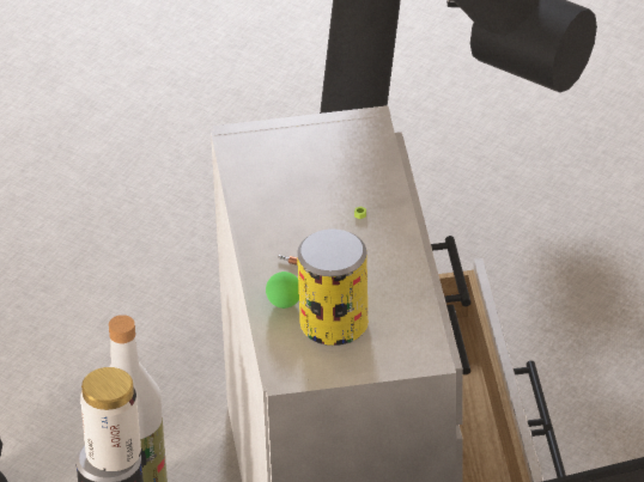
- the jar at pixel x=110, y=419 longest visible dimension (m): 0.12
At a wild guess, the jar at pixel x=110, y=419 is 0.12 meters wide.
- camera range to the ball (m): 4.12
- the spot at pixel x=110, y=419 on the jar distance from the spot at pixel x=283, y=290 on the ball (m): 0.26
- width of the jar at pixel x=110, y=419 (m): 0.06
